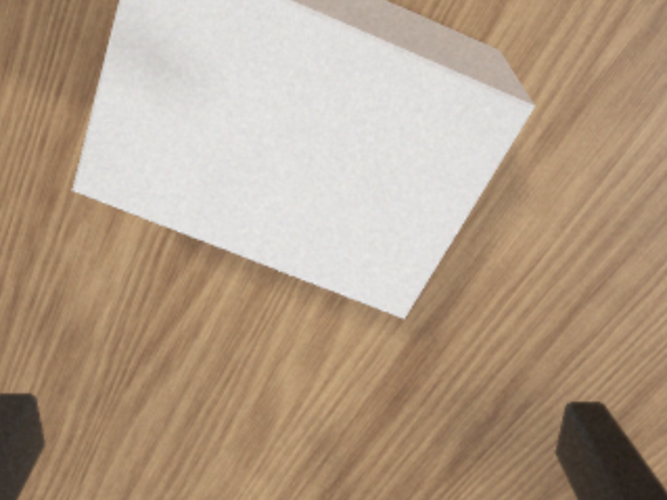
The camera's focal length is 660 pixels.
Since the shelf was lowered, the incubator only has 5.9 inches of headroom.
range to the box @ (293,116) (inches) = 5.5
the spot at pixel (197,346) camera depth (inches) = 9.2
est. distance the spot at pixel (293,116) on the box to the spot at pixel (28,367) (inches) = 6.5
